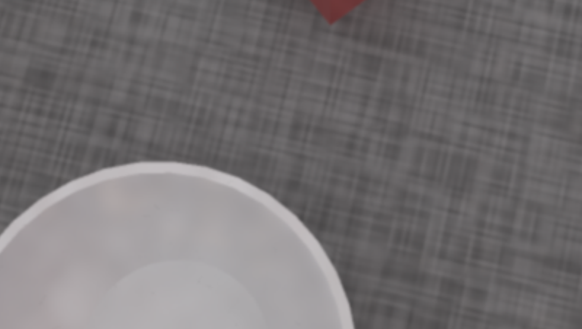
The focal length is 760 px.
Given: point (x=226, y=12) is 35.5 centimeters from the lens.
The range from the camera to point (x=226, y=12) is 35.5 centimeters.
